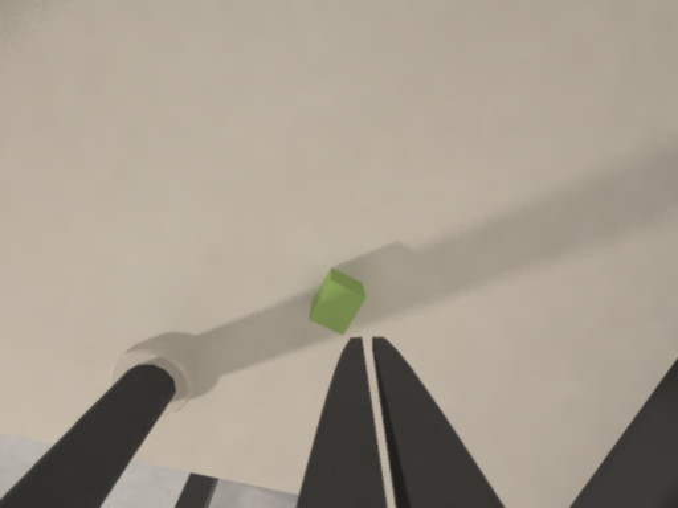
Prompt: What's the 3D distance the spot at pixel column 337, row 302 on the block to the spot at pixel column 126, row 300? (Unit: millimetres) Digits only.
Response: 231

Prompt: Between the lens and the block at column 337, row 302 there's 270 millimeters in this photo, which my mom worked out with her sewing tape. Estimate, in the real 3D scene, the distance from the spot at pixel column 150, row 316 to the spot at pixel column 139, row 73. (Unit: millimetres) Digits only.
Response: 224

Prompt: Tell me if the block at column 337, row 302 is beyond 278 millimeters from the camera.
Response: No.

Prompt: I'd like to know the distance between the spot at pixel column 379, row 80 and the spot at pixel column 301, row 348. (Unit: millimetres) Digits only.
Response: 268

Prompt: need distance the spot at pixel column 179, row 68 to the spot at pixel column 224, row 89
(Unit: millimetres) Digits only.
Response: 38

